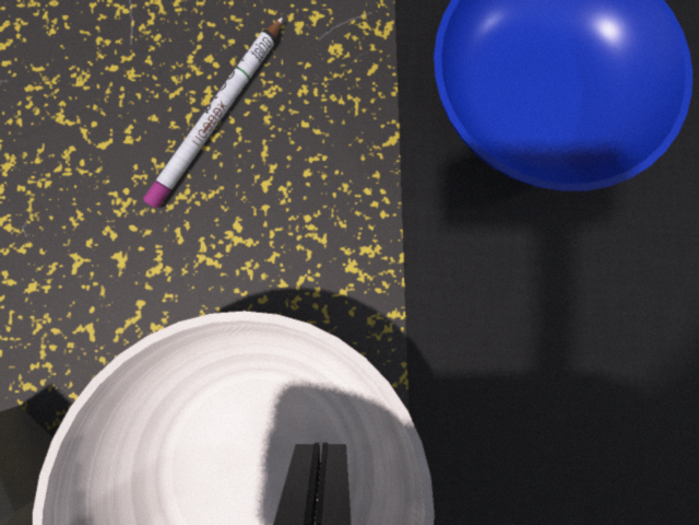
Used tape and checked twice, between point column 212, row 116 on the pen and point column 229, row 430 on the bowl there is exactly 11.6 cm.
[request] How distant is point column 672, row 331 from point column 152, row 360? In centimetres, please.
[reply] 18.7
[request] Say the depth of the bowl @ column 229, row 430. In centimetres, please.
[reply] 12.3
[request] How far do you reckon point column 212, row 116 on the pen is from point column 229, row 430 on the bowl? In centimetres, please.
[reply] 11.6
